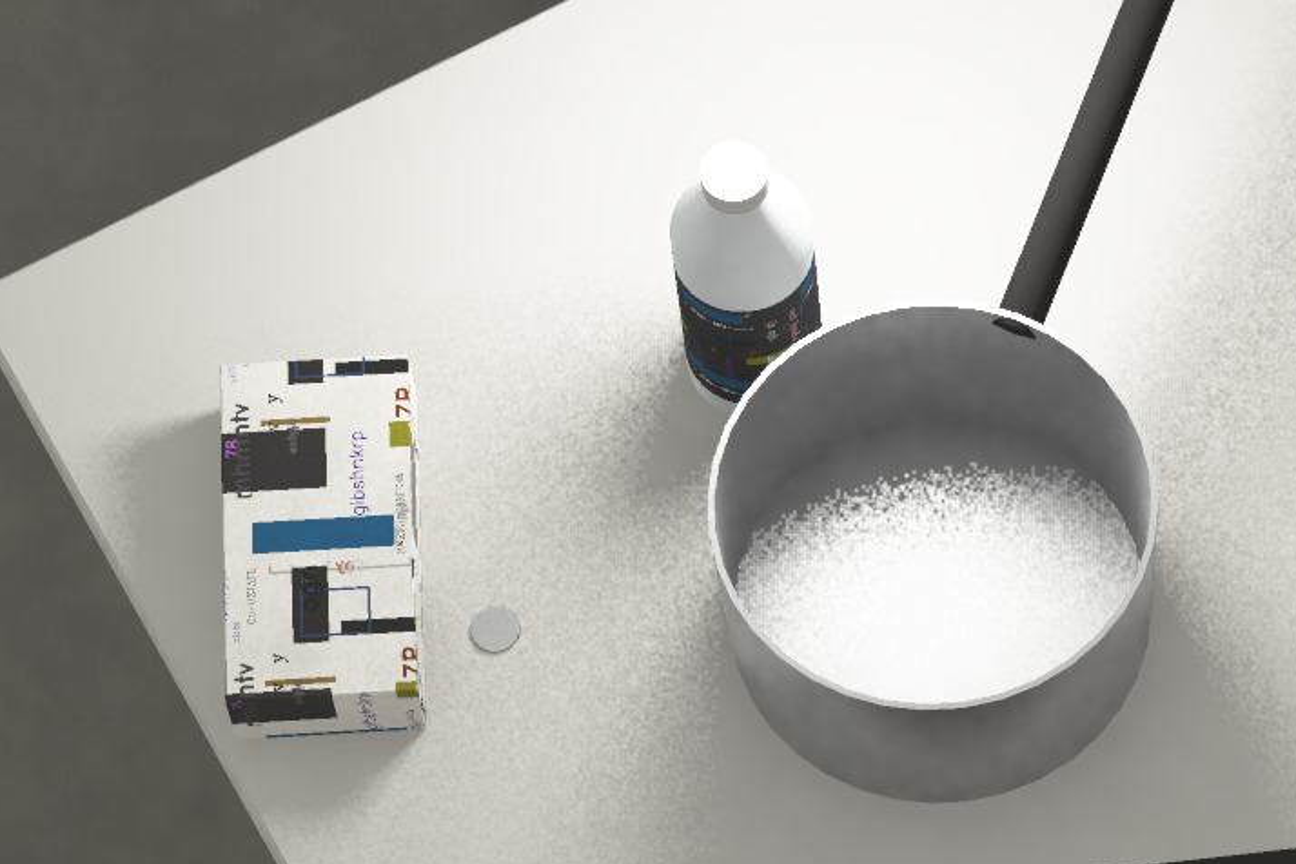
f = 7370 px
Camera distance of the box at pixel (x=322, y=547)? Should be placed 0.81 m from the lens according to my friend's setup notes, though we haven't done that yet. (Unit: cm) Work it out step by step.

Physical span ≈ 8.9 cm
Endpoints: (223, 549), (419, 544)
Apparent span = √((419 - 223)² + (549 - 544)²) = 196 px
Distance from the camera = focal length × physical span / apparent span = 7370 × 8.9 / 196 = 334.7 cm
